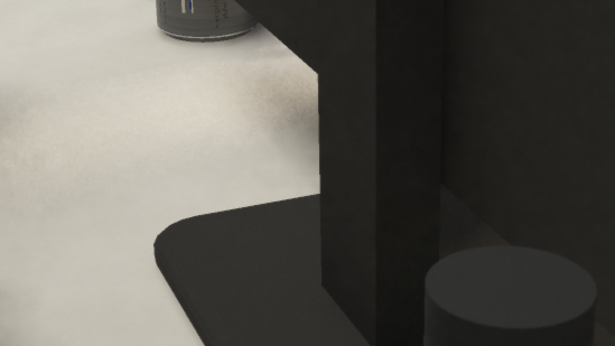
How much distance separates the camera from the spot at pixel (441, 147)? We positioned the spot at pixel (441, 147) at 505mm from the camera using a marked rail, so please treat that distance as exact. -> 505mm
